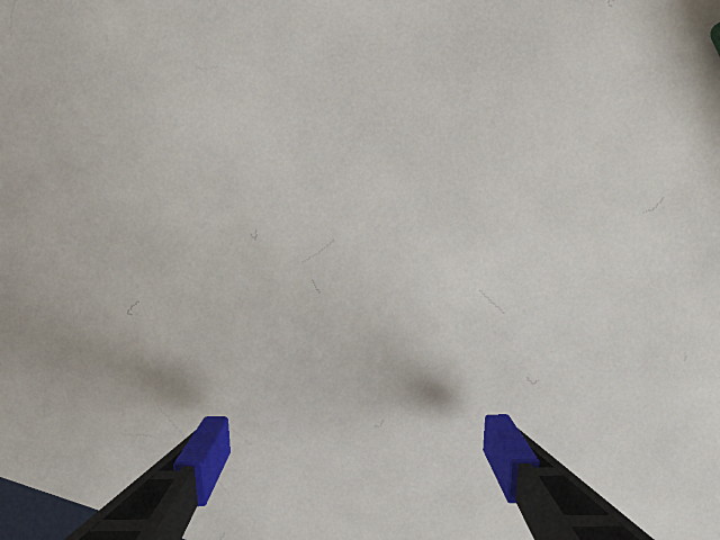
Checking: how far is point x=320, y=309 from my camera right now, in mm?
~139 mm
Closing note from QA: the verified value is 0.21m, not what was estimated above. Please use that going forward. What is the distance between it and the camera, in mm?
210 mm
